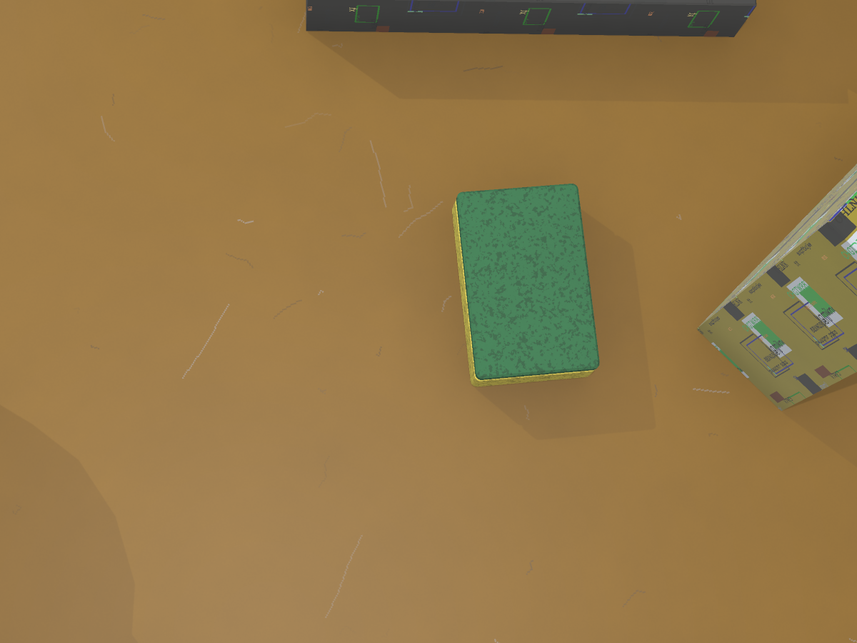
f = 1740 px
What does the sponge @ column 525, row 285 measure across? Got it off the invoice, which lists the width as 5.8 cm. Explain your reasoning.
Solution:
Real size ≈ 5.8 cm (your figure)
There's nothing to calculate: the width is 5.8 cm.
